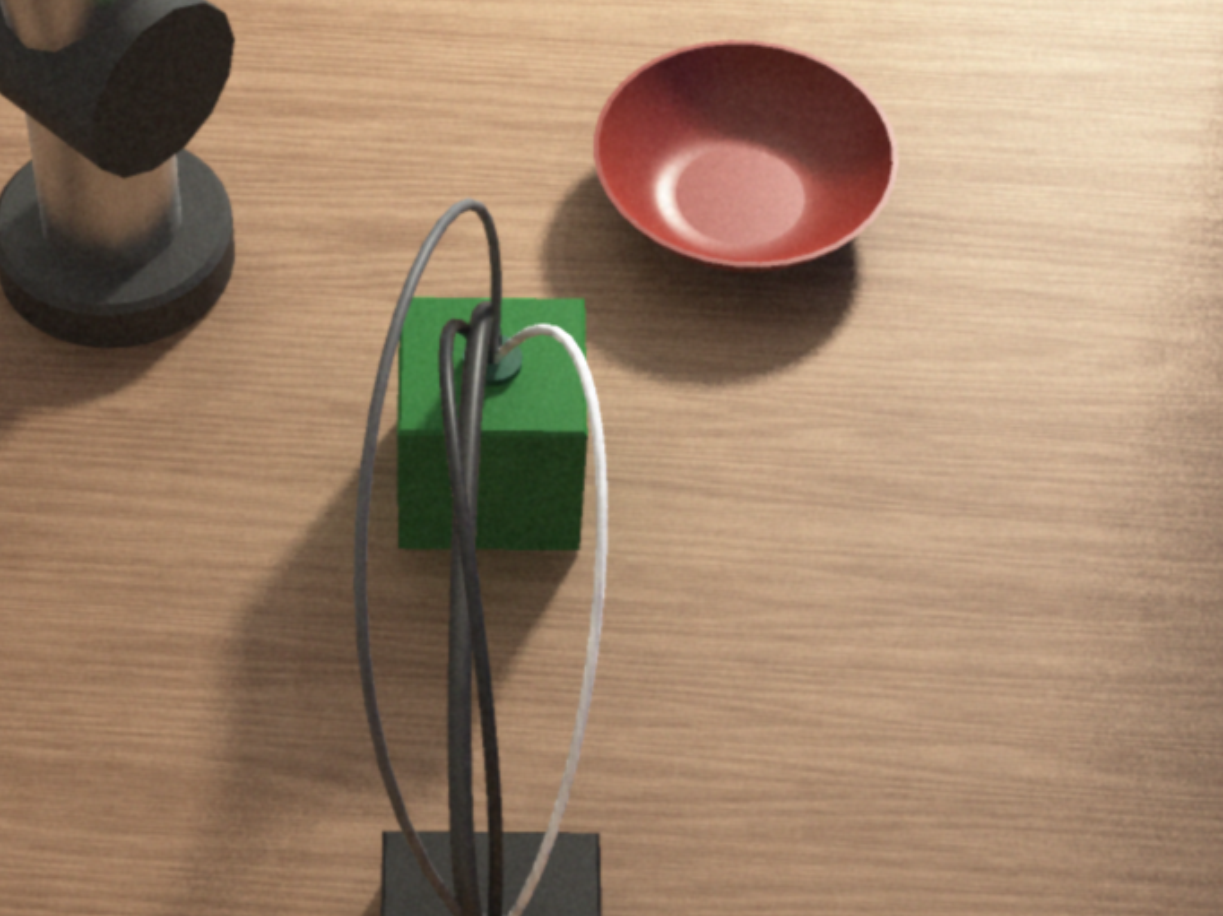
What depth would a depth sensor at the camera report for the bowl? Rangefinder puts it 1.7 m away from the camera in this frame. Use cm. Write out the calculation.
Depth ≈ 170.0 cm (from the question)
There's nothing to calculate: the depth is 170.0 cm.
